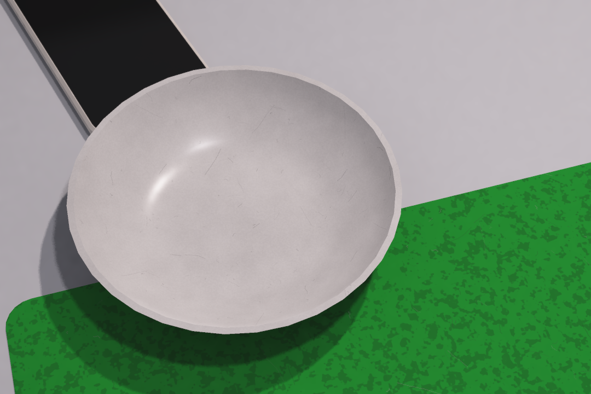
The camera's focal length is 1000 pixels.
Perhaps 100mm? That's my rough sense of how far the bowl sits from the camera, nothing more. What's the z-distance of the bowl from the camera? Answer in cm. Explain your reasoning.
Real size ≈ 14.7 cm
Endpoints: (67, 208), (401, 189)
Apparent size = √((401 - 67)² + (208 - 189)²) = 335 px
Distance from the camera = focal length × real size / apparent size = 1000 × 14.7 / 335 = 43.9 cm
